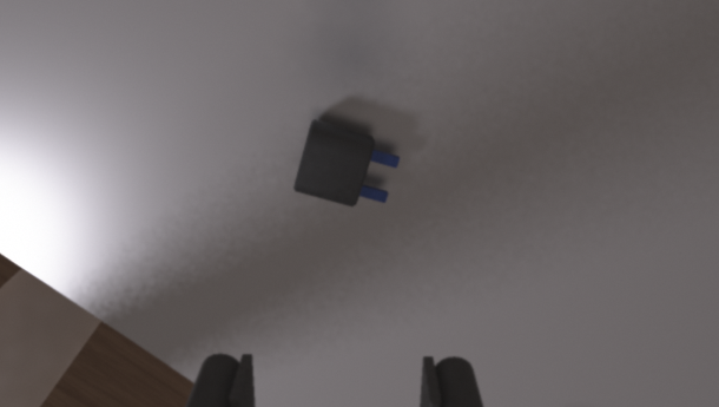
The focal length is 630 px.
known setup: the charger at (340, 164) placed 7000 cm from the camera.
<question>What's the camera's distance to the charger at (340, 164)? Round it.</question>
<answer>Roughly 34 cm. The 7000 cm figure must have the wrong number or unit.</answer>
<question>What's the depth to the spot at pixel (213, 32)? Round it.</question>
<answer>34 cm.</answer>
